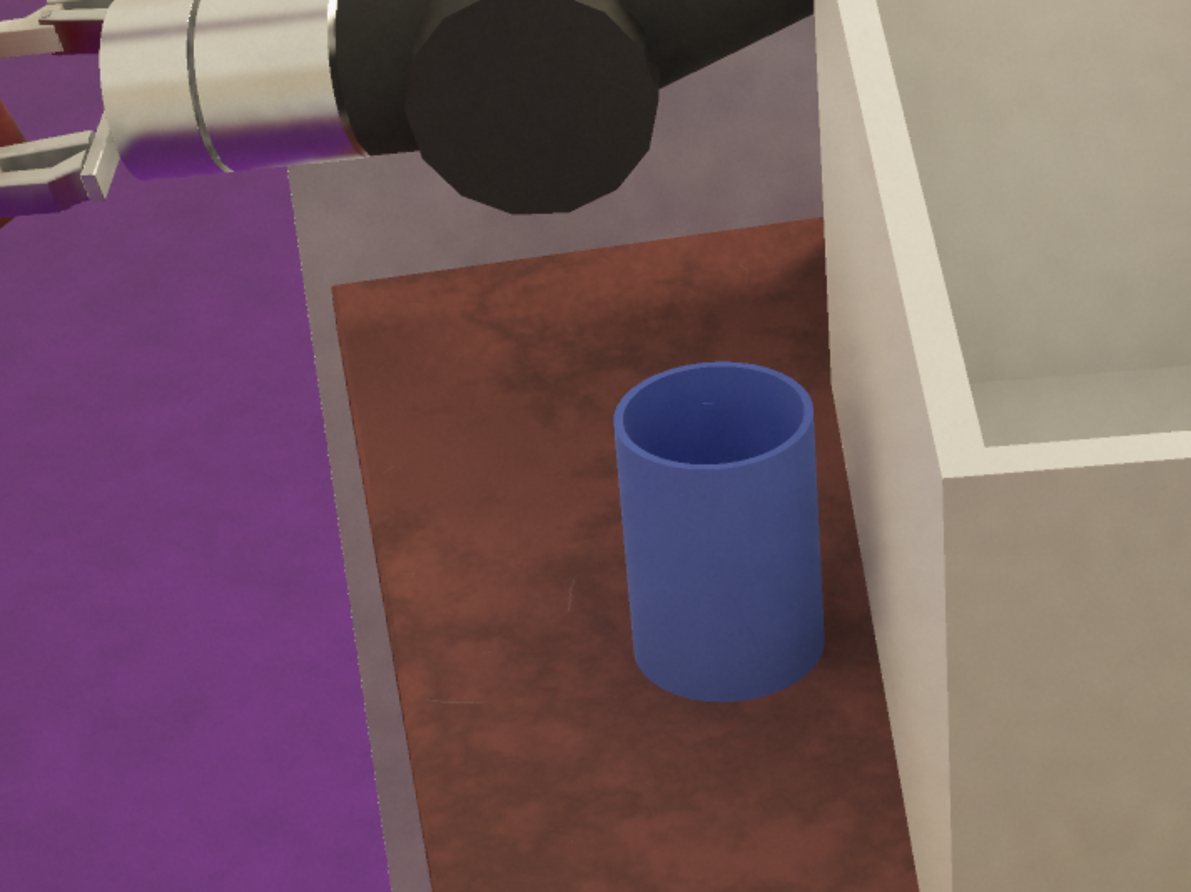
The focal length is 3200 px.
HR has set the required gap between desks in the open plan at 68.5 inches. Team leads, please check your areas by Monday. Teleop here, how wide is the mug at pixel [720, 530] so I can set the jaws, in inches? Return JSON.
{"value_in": 2.6}

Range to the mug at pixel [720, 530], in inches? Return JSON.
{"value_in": 41.6}

